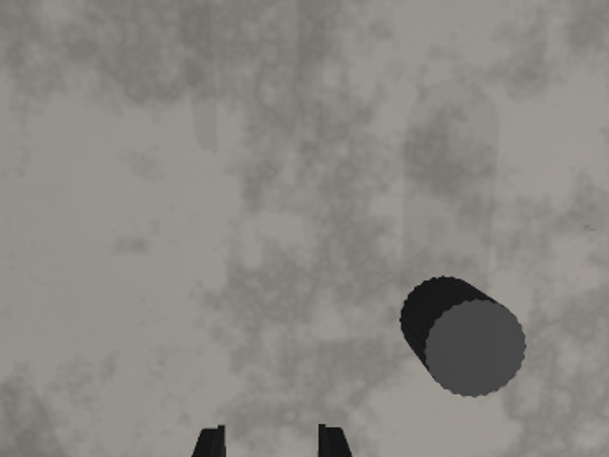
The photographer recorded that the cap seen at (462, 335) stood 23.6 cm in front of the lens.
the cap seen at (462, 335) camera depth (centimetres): 23.6
